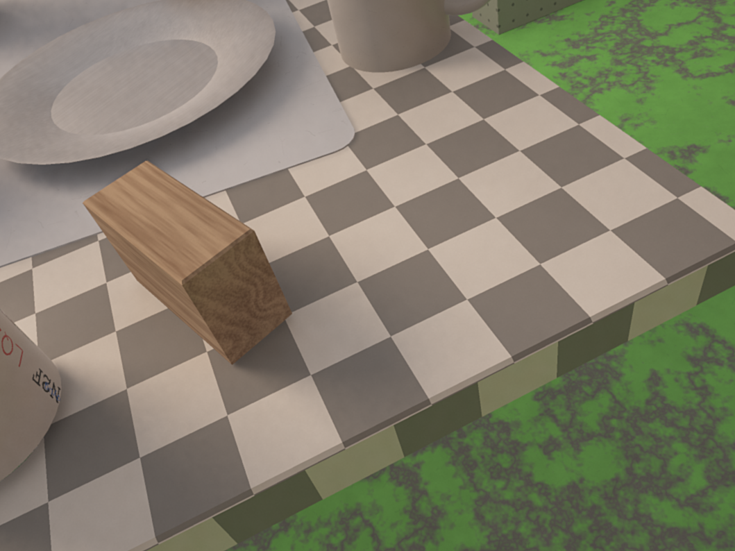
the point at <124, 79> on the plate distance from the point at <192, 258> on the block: 10.5 inches.
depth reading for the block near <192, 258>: 8.9 inches.
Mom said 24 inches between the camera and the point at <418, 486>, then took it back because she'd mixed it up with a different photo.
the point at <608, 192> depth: 10.9 inches.
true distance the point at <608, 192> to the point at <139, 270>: 8.1 inches.
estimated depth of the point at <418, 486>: 35 inches.
